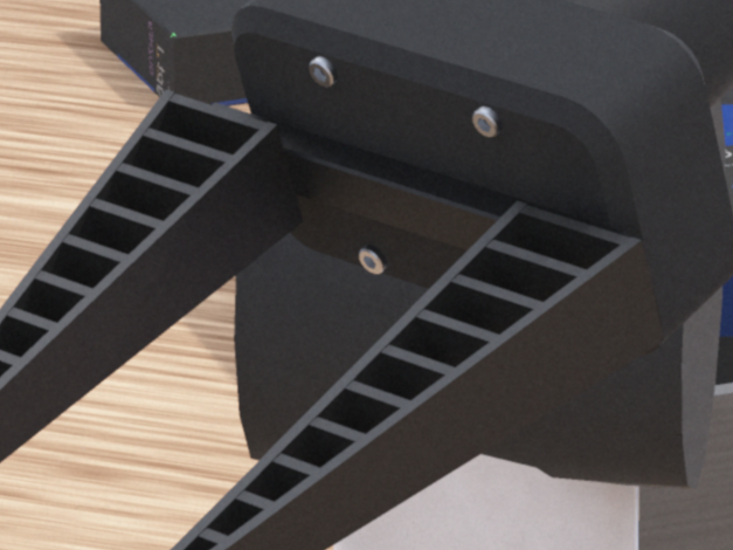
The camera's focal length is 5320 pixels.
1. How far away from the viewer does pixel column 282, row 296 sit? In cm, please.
128.5 cm.
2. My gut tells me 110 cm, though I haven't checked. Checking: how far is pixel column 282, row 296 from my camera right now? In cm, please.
128.5 cm.
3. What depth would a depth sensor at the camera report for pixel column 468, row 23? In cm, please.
83.2 cm.
